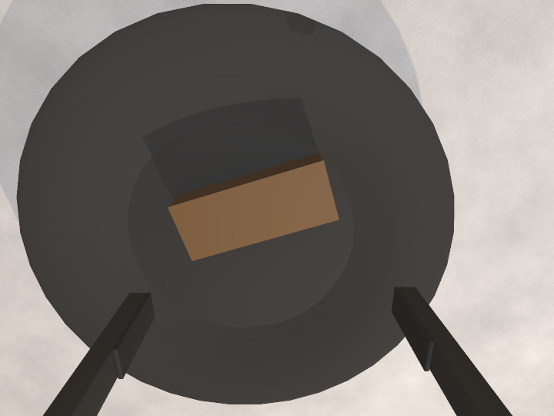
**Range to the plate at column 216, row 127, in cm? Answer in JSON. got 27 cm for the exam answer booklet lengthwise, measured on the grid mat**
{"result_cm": 17}

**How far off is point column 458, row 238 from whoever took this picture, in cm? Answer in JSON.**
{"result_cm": 19.7}

